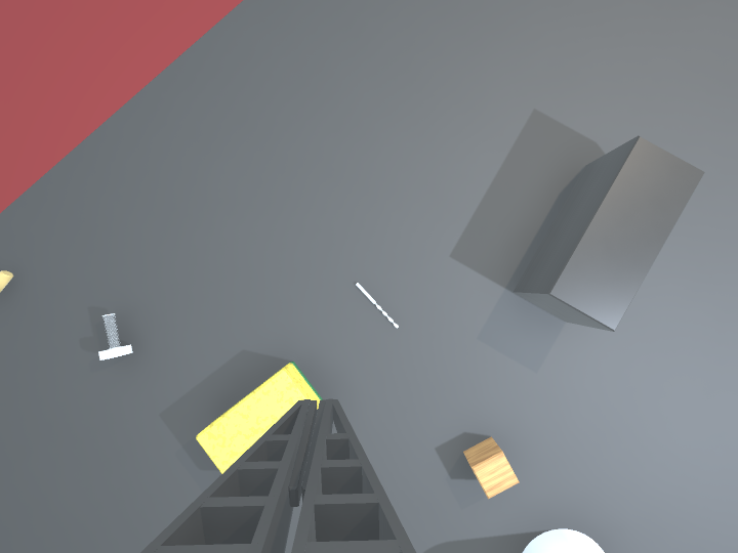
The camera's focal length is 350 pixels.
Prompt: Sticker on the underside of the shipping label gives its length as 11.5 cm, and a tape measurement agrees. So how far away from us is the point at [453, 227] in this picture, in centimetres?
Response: Roughly 31.9 cm

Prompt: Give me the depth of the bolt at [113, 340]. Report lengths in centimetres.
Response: Roughly 31 cm

